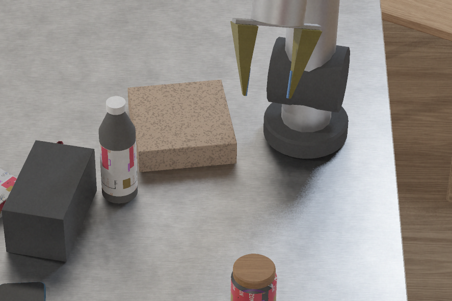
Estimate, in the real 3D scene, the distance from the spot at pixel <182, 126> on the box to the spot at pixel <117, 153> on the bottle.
roughly 18 centimeters

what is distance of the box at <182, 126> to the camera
roughly 254 centimeters

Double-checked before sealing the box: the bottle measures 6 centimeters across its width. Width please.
6 centimeters

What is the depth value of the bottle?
roughly 253 centimeters

